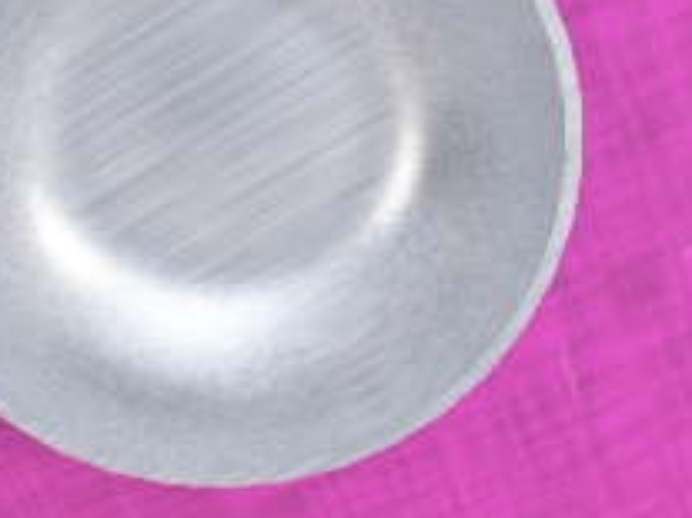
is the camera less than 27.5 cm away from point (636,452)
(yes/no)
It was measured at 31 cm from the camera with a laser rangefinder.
No
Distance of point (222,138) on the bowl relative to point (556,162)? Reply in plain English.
It comes to 7.9 cm.
